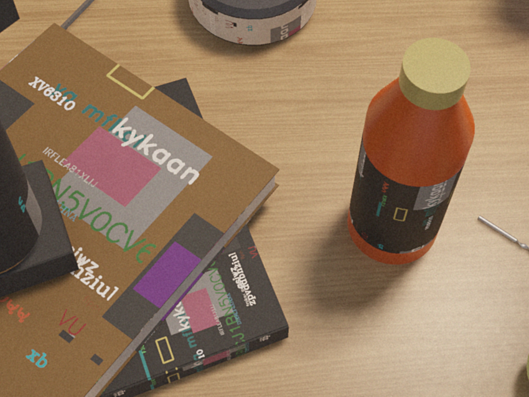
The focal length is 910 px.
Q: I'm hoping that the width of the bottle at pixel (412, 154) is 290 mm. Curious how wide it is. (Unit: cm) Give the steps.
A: Distance from the camera ≈ 43.5 cm
Endpoints: (362, 134), (462, 167)
Apparent size = √((462 - 362)² + (167 - 134)²) = 105 px
Physical size = distance from the camera × apparent size / focal length = 43.5 × 105 / 910 = 5.0 cm
